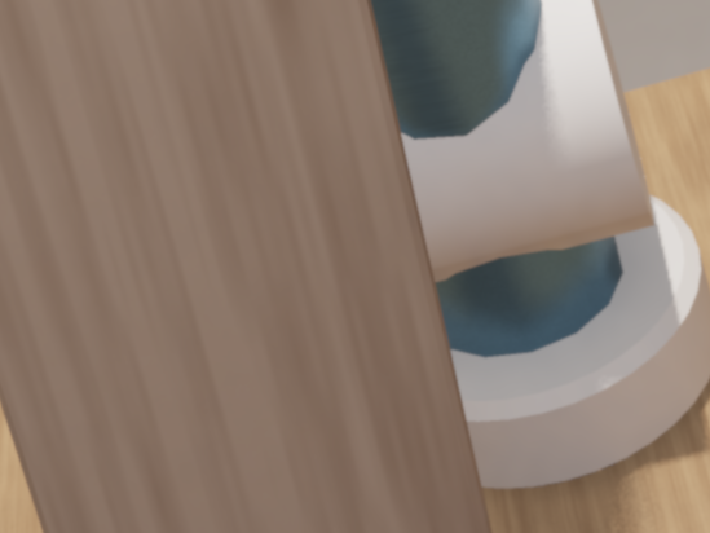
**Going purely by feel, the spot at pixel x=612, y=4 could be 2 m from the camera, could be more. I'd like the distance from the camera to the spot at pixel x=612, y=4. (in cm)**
217.7 cm

